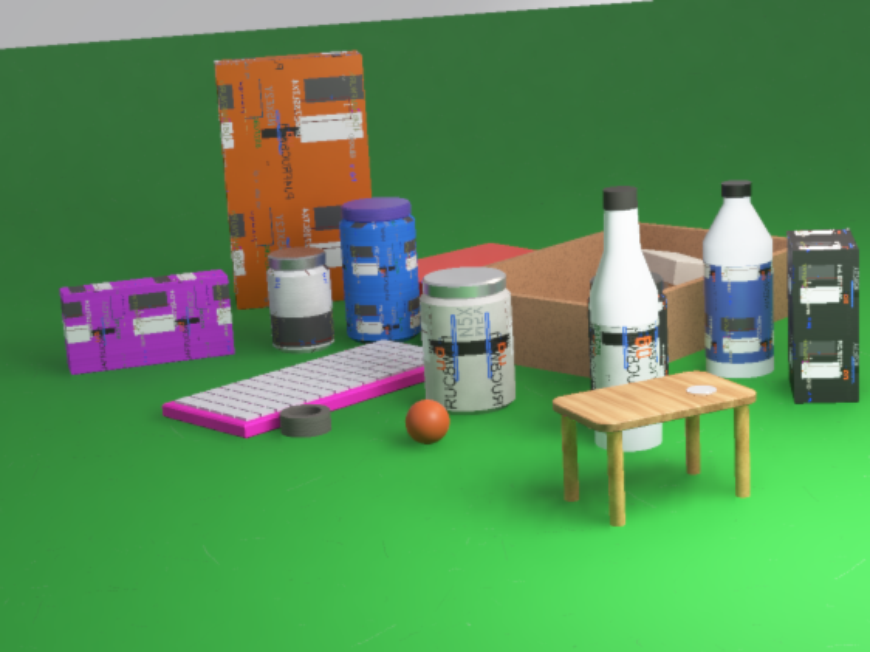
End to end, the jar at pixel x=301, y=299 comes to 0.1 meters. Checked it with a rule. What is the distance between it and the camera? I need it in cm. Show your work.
Physical span = 10.0 cm (as stated)
Opposite edges: (296, 248), (304, 352)
Span in pixels = √((304 − 296)² + (352 − 248)²) = 104 px
Focal length ≈ 1900 px
Depth = focal length × physical span / span in pixels = 1900 × 10.0 / 104 = 182.7 cm
